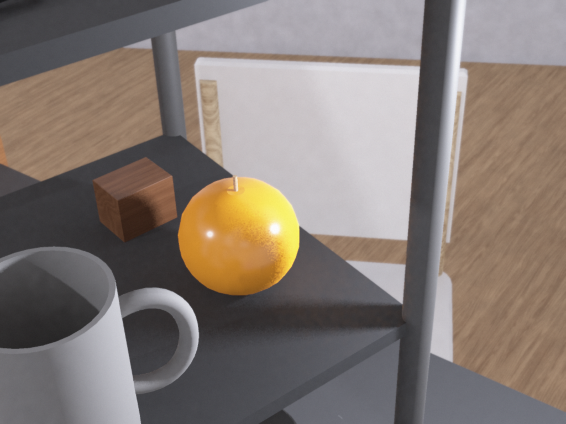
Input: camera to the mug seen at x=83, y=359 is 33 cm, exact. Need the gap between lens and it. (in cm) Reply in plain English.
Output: Using the given value, 33 cm.
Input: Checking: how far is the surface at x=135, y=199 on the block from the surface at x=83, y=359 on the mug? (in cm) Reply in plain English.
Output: 17.2 cm
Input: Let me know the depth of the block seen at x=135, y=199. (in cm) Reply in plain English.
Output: It's 49 cm away.
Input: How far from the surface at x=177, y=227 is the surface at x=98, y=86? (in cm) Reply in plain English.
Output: It comes to 221.4 cm.
